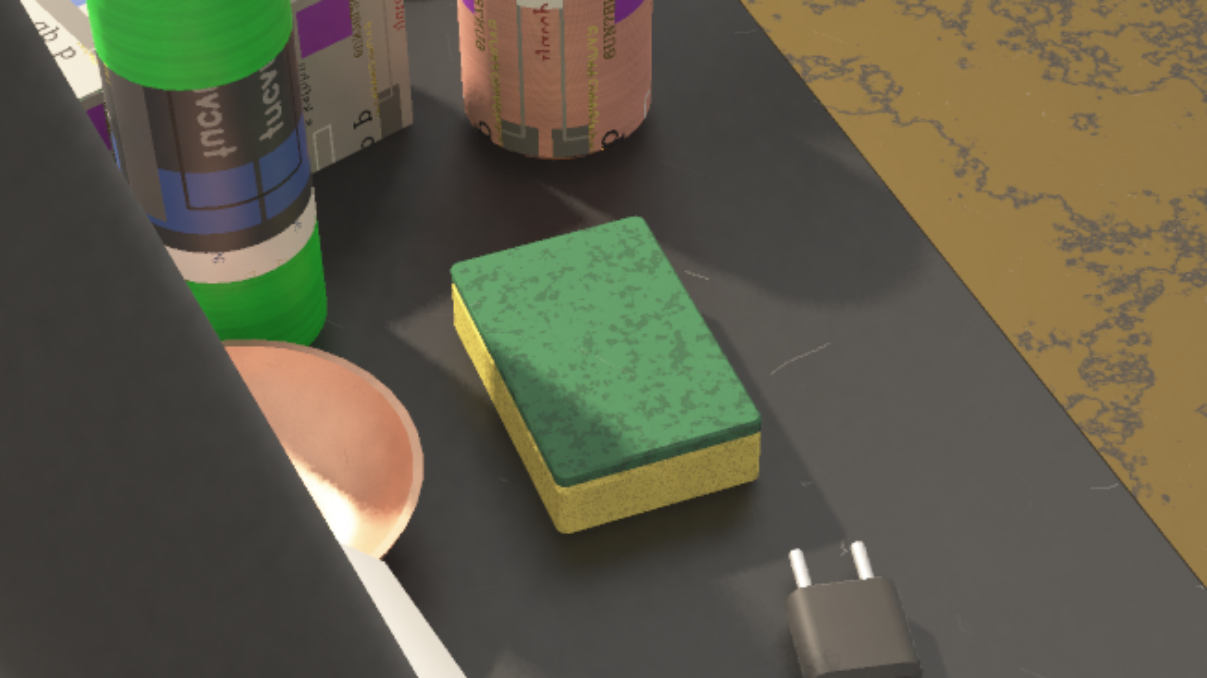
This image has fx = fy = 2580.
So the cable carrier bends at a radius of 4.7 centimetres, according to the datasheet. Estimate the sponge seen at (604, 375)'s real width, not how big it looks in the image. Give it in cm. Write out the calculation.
Depth ≈ 81.1 cm
Edge pixels: (503, 423), (704, 320)
Apparent size = sqrt((704 - 503)^2 + (423 - 320)^2) = 226 px
True size = depth * apparent size / focal length = 81.1 * 226 / 2580 = 7.1 cm
